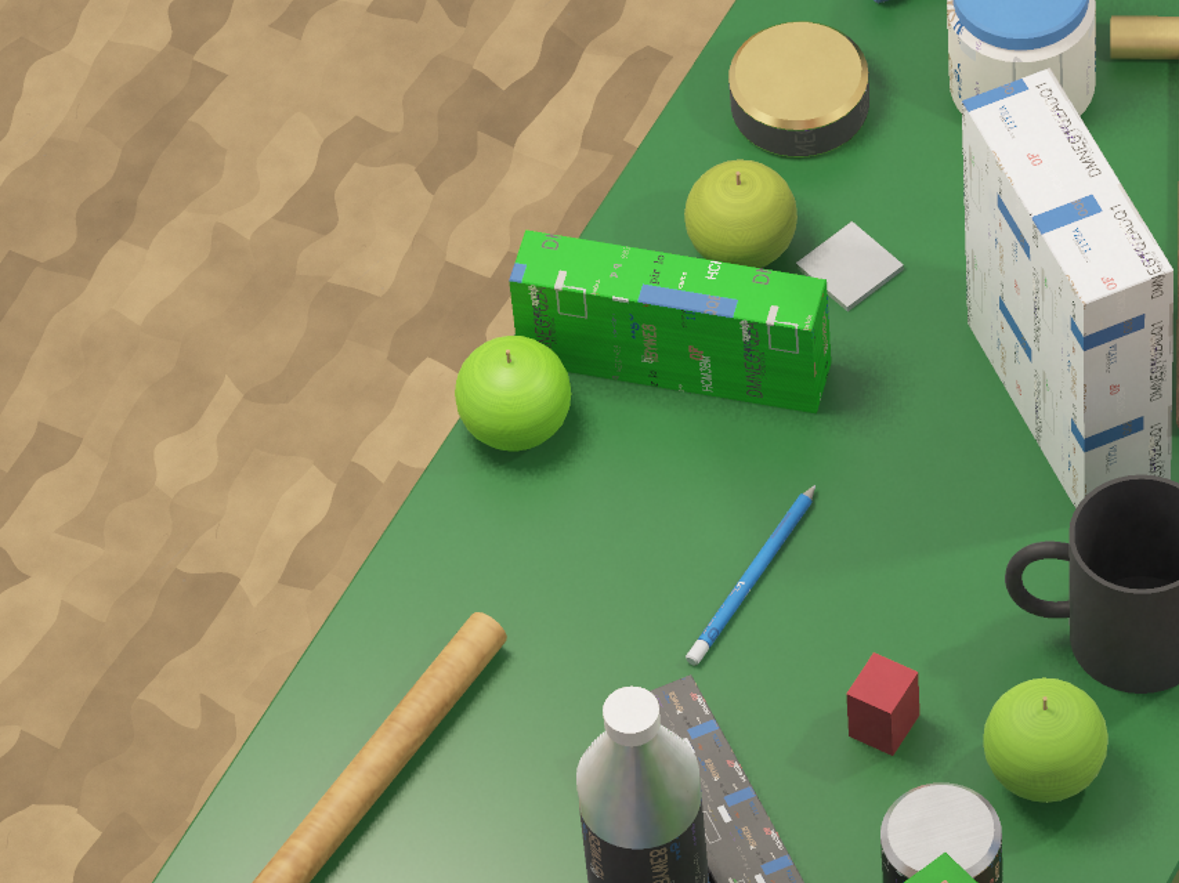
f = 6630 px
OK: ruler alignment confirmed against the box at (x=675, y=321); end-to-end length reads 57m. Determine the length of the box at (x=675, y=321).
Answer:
Roughly 0.19m. The 57m figure must have the wrong number or unit.
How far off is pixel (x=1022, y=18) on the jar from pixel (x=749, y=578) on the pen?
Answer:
0.39m.
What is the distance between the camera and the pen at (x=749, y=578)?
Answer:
3.84m.
